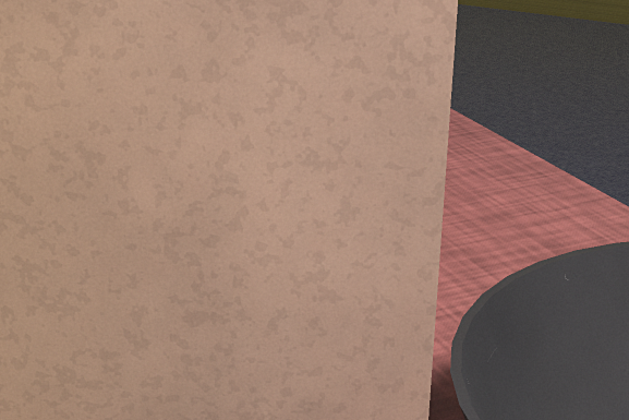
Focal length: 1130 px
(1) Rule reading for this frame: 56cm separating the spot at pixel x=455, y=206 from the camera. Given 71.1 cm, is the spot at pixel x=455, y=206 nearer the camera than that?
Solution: yes
